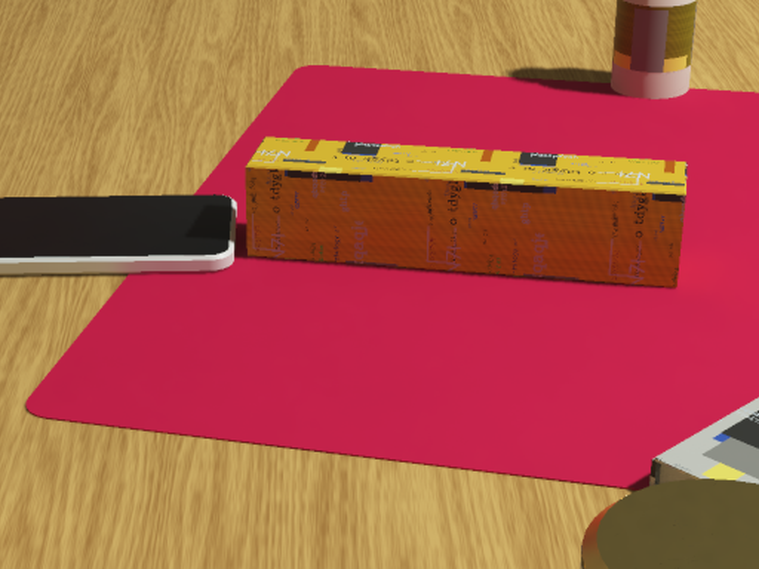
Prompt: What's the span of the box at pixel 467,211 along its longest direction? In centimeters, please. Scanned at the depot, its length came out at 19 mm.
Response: It looks closer to 18.6 cm, so I'd double-check that 19 mm.

